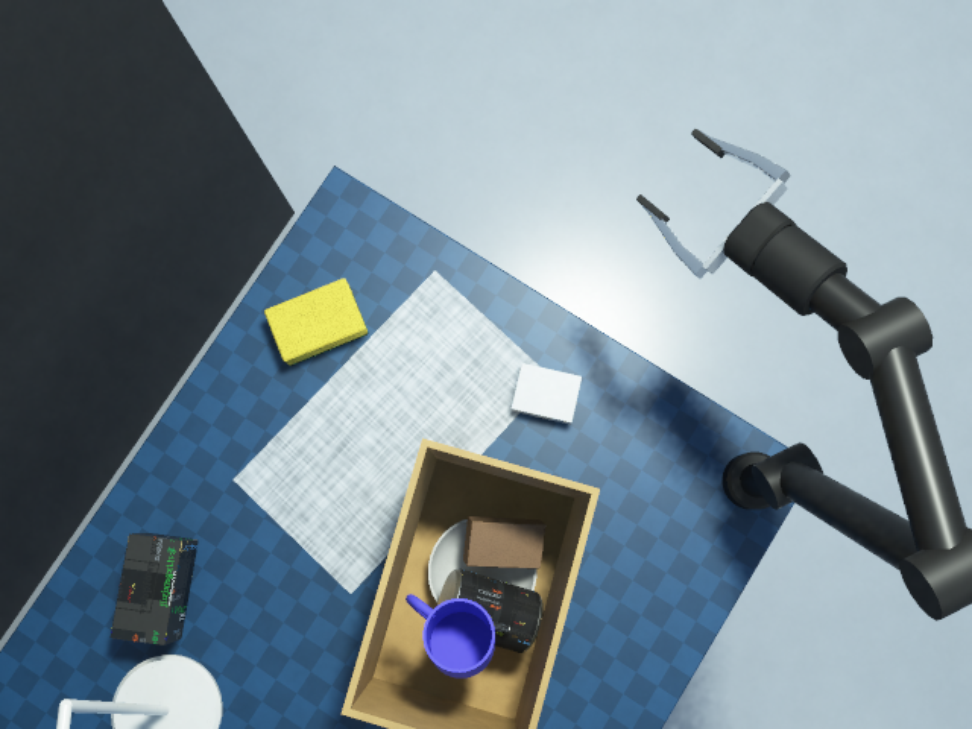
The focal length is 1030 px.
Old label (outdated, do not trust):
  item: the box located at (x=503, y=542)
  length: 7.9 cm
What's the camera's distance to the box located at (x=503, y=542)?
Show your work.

Real span: about 9.6 cm
Endpoints: (466, 540), (543, 544)
Apparent span = sqrt((543 - 466)^2 + (544 - 540)^2) = 77 px
Distance from the camera = focal length * real span / apparent span = 1030 * 9.6 / 77 = 128.4 cm
